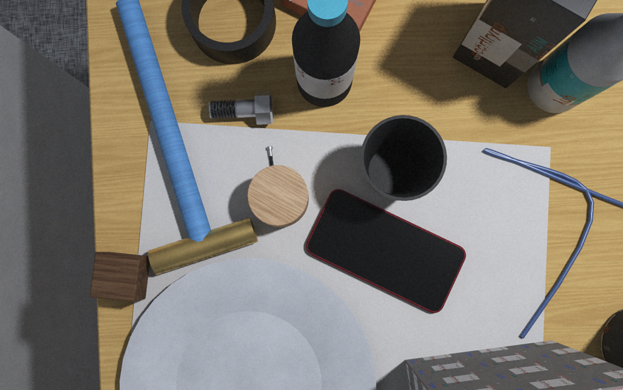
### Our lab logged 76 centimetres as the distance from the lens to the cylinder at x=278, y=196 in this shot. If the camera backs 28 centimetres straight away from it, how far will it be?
104 centimetres

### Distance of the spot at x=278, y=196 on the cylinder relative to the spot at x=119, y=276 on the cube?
Approx. 20.4 centimetres

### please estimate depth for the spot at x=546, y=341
Approx. 79.8 centimetres

